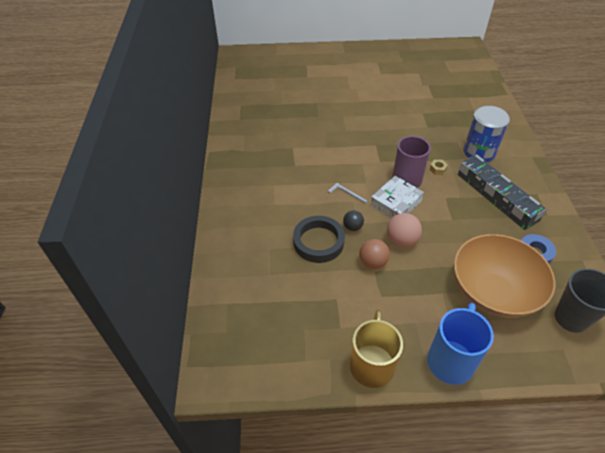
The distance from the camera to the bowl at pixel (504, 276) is 92cm.
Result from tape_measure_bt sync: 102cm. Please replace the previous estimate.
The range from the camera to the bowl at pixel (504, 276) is 102cm.
